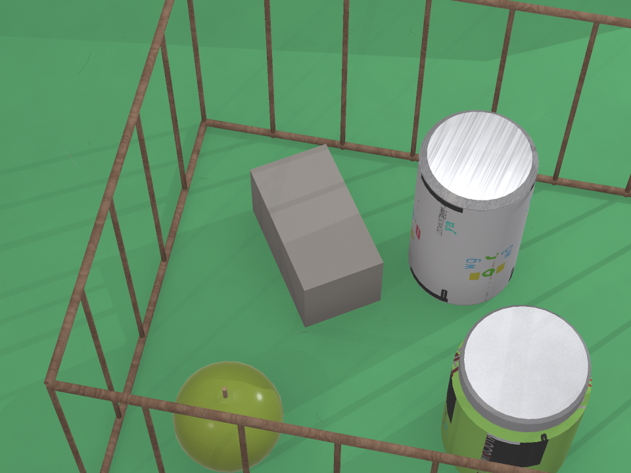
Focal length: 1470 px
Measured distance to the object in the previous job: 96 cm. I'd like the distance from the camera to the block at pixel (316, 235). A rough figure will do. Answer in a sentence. The block at pixel (316, 235) has a depth from the camera of 87 cm.
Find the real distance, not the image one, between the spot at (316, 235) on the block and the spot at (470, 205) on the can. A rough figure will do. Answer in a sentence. In the real scene, the spot at (316, 235) on the block and the spot at (470, 205) on the can are separated by 11 cm, point to point.
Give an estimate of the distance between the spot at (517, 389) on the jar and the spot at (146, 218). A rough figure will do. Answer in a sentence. A string stretched from the spot at (517, 389) on the jar to the spot at (146, 218) would measure 29 cm.
